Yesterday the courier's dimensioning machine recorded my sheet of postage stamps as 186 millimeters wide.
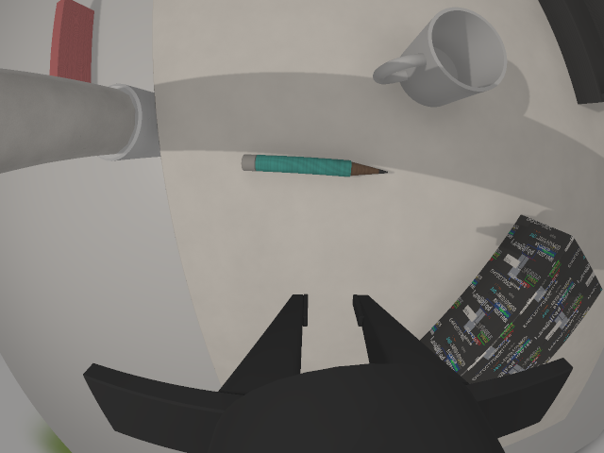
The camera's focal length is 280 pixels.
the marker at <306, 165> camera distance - 257 millimeters
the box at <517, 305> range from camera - 208 millimeters
